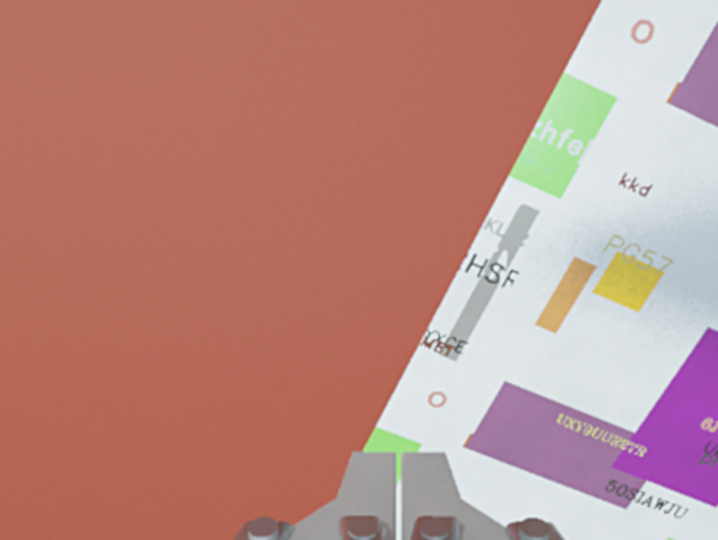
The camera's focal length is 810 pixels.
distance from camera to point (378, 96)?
About 25.1 centimeters
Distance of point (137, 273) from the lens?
About 28 centimeters
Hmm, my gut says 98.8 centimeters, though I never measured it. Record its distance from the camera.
About 28 centimeters
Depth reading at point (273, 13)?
About 24.3 centimeters
